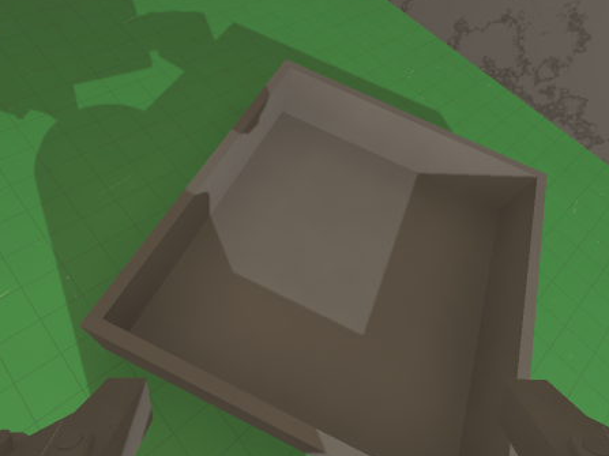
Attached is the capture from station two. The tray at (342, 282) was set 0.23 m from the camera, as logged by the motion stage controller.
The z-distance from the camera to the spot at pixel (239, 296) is 0.21 m.
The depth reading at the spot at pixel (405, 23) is 0.39 m.
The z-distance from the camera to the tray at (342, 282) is 0.23 m.
